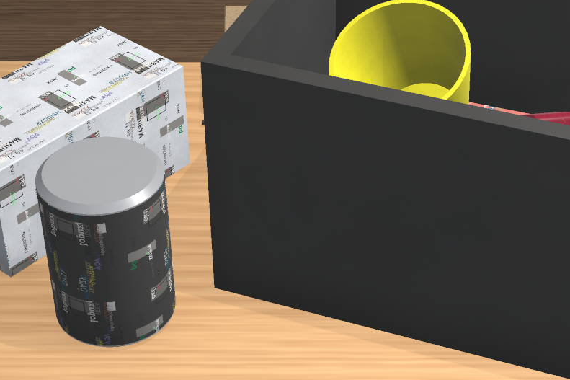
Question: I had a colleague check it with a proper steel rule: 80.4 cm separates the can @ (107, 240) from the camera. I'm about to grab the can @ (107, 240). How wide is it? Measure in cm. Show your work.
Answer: Depth = 80.4 cm (as stated)
Endpoints: (46, 247), (169, 236)
Size in pixels = √((169 − 46)² + (247 − 236)²) = 123 px
Focal length ≈ 1370 px
Actual size = depth × size in pixels ÷ focal length = 80.4 × 123 ÷ 1370 = 7.2 cm
